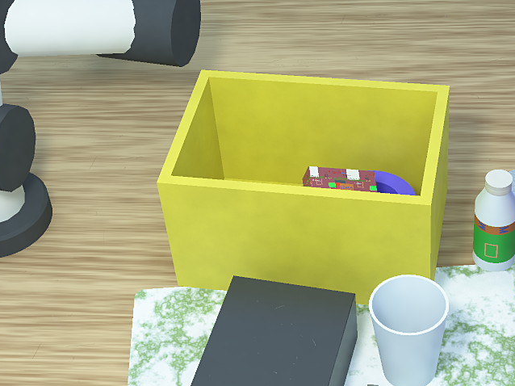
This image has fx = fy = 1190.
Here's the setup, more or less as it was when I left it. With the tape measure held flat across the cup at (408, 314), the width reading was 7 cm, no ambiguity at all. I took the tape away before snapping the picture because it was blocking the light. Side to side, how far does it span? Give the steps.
Physical size ≈ 7.0 cm (as stated)
There's nothing to calculate: the width is 7.0 cm.
